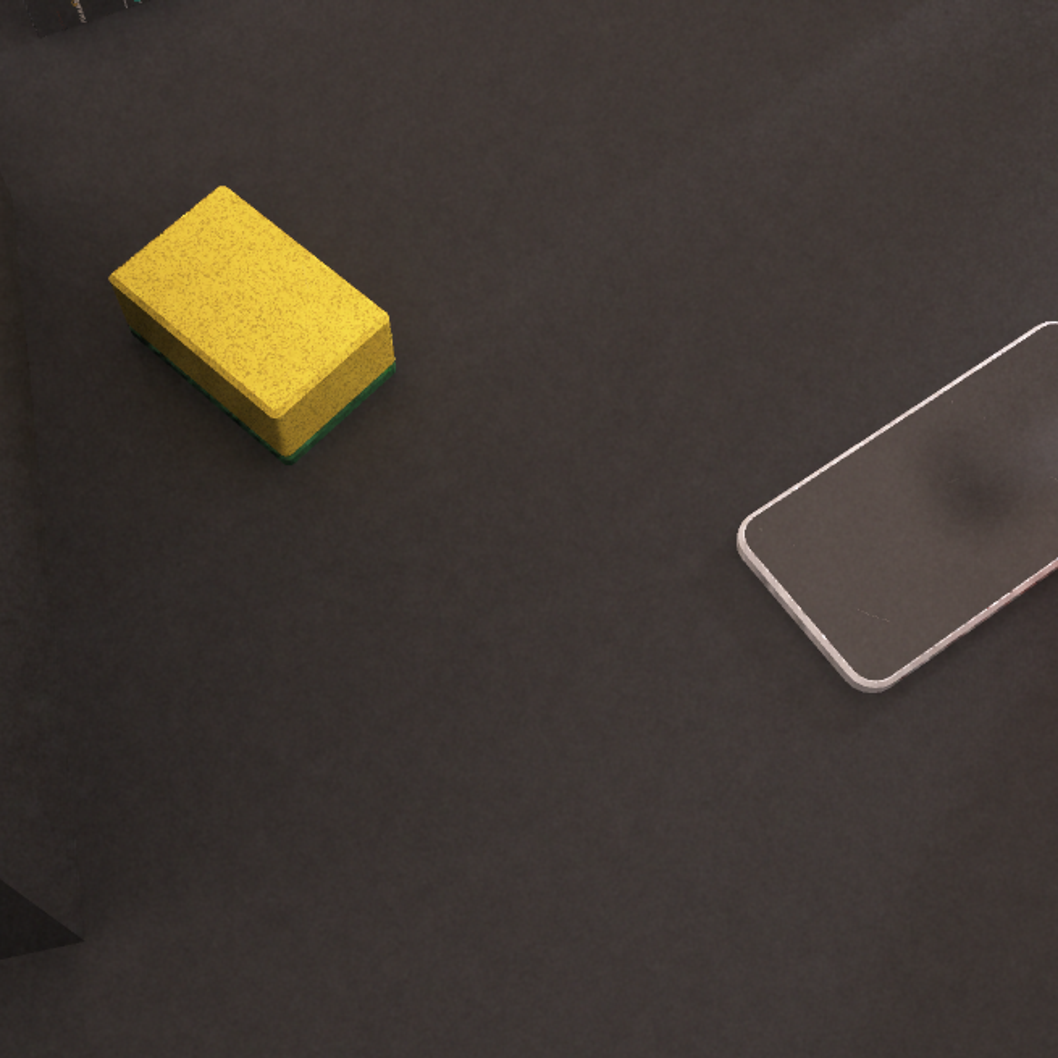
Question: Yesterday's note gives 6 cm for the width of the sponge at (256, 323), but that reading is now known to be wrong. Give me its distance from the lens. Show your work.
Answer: Actual span ≈ 6.3 cm
Endpoints: (197, 388), (310, 255)
Span in pixels = √((310 − 197)² + (388 − 255)²) = 175 px
Focal length ≈ 1500 px
Distance = focal length × actual span ÷ span in pixels = 1500 × 6.3 ÷ 175 = 54.0 cm
